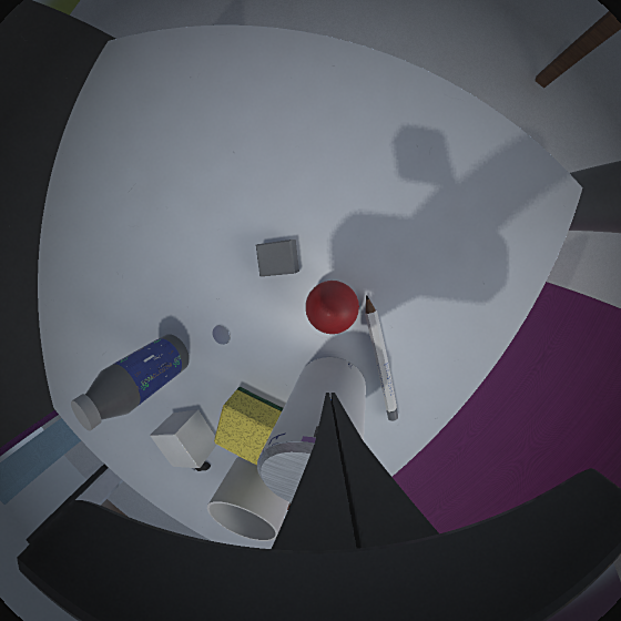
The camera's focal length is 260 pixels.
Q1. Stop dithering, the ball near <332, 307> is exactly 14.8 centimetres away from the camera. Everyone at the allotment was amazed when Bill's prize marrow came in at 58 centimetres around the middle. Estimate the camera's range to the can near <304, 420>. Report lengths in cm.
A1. about 12 centimetres

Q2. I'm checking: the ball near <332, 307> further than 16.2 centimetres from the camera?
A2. no

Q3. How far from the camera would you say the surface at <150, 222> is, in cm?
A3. about 19.5 centimetres

